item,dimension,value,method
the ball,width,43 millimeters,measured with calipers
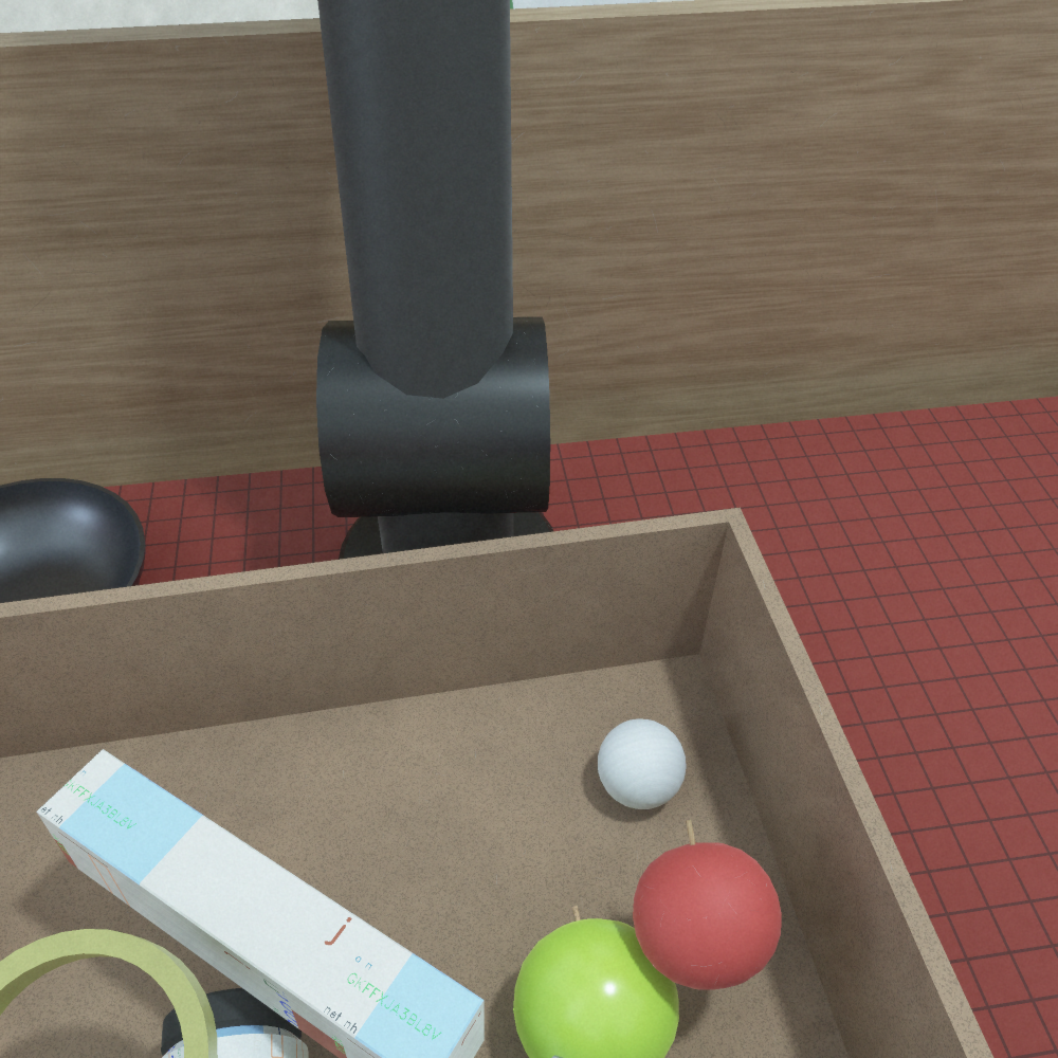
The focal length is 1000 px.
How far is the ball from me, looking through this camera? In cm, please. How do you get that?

Real span = 4.3 cm, as given
Opposite edges: (598, 764), (685, 764)
Apparent span = 685 − 598 = 87 px
Distance from the camera = focal length × real span / apparent span = 1000 × 4.3 / 87 = 49.4 cm
